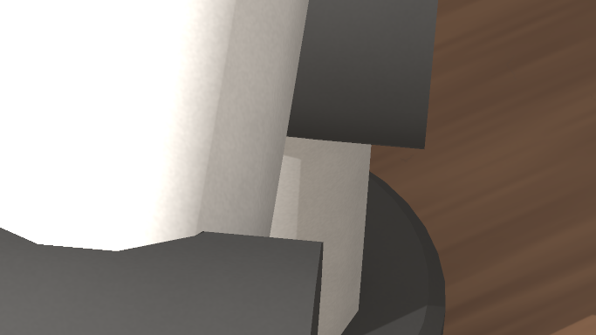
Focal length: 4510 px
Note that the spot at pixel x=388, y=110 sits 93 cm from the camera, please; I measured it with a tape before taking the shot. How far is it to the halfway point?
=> 46.5 cm
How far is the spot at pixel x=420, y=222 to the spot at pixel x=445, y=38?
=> 9.1 cm
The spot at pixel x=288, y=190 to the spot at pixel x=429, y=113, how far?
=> 15.2 cm
